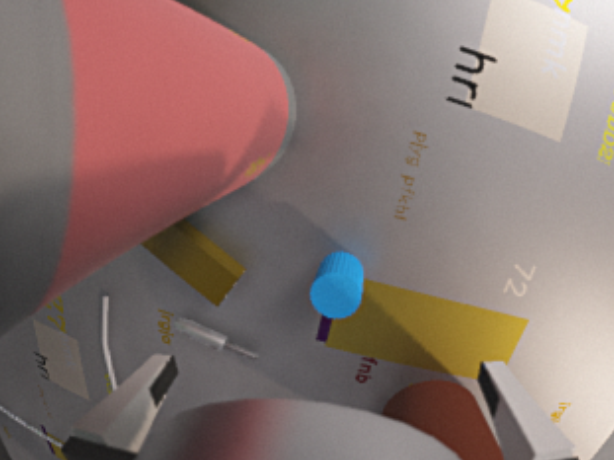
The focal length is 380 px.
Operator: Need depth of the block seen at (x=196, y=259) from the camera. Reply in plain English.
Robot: It's about 168 mm away.
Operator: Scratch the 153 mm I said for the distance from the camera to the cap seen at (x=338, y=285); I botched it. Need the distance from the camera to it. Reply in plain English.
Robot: 145 mm or so.
